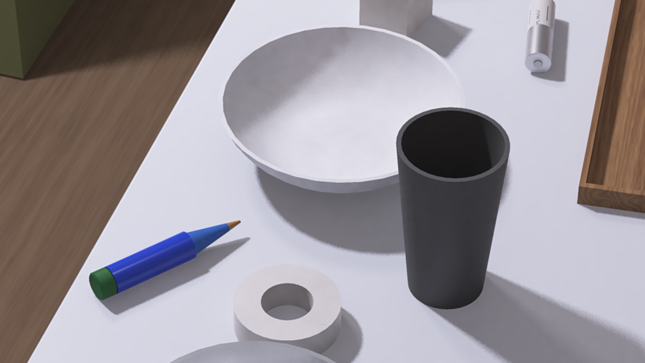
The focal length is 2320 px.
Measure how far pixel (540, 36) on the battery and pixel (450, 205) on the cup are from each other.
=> As the crow flies, pixel (540, 36) on the battery to pixel (450, 205) on the cup is 0.9 feet.
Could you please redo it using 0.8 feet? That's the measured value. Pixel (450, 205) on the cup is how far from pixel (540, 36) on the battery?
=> Between pixel (540, 36) on the battery and pixel (450, 205) on the cup, the distance is 0.8 feet.
